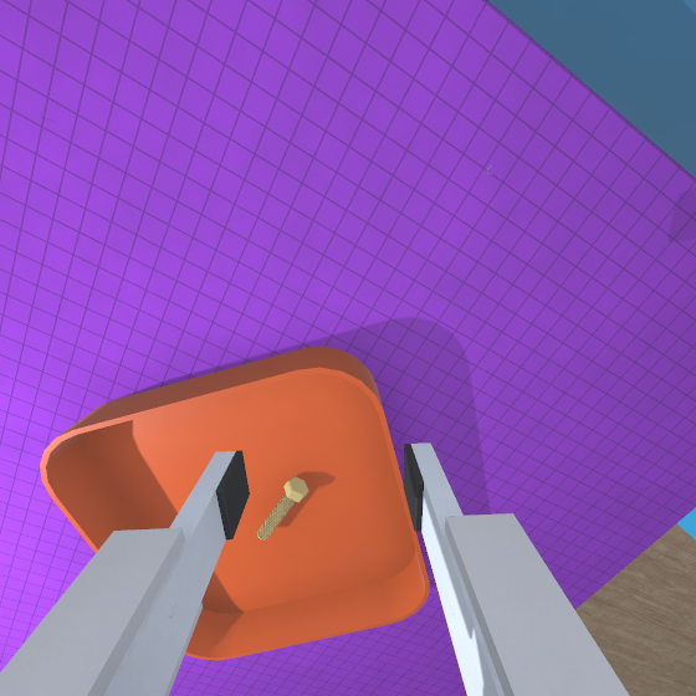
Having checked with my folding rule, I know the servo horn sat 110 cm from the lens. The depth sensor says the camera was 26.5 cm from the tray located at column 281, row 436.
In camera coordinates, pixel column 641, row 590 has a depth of 173.8 cm.
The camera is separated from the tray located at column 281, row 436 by 26.5 cm.
